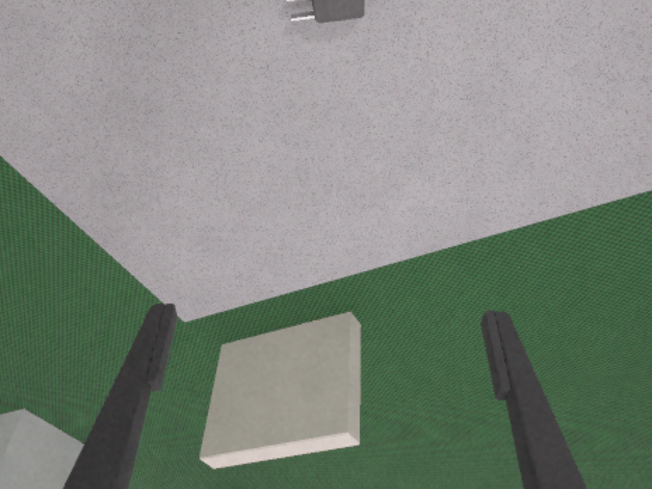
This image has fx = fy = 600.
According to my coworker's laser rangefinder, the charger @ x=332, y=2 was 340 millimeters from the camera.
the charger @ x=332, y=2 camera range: 340 millimeters.
